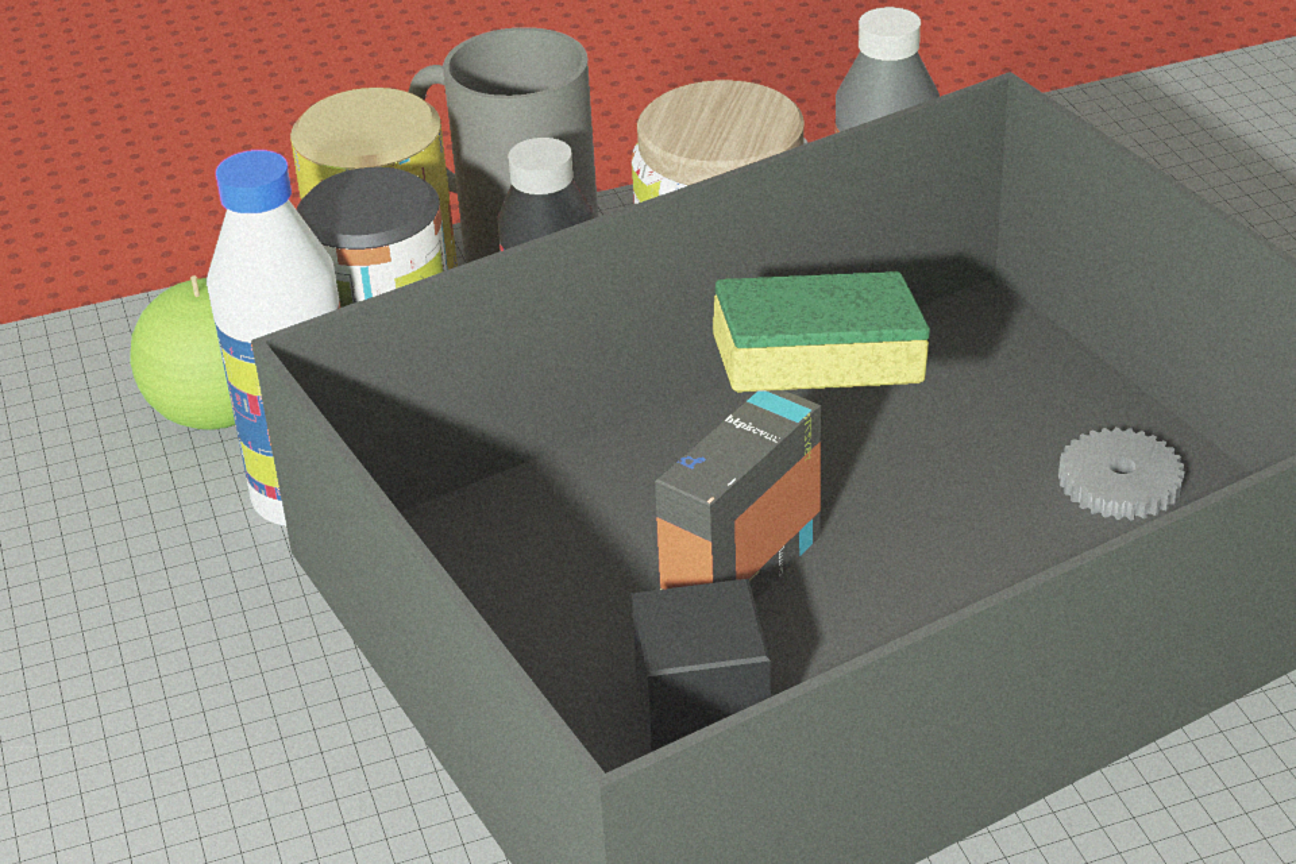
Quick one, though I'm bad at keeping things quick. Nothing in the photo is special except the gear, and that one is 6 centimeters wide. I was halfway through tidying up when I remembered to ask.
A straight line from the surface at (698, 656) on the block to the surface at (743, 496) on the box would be 9 centimeters long.
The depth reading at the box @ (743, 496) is 98 centimeters.
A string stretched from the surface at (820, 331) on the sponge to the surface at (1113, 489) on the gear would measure 17 centimeters.
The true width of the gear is 6 centimeters.
